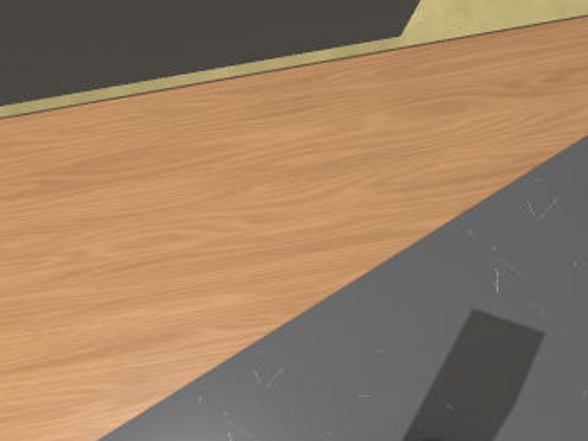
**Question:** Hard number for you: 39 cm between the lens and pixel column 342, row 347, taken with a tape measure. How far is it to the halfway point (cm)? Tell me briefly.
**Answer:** That would be 19.5 cm.

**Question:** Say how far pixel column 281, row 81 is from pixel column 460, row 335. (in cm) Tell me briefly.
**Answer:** The distance from pixel column 281, row 81 to pixel column 460, row 335 is 26.1 cm.

